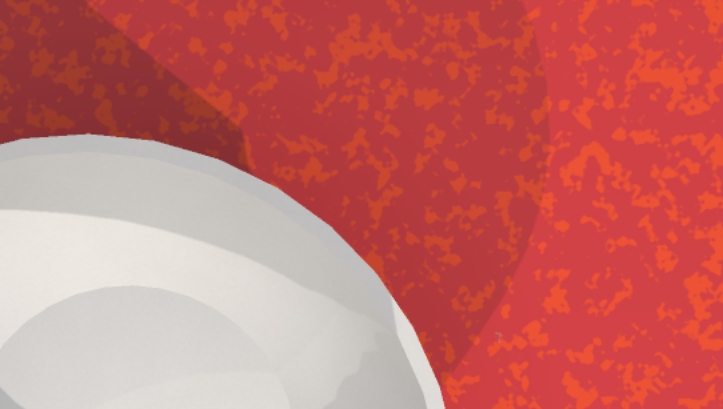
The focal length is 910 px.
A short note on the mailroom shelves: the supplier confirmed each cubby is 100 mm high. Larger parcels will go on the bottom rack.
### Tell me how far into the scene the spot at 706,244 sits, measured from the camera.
around 192 mm

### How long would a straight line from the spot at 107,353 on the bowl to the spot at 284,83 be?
around 67 mm

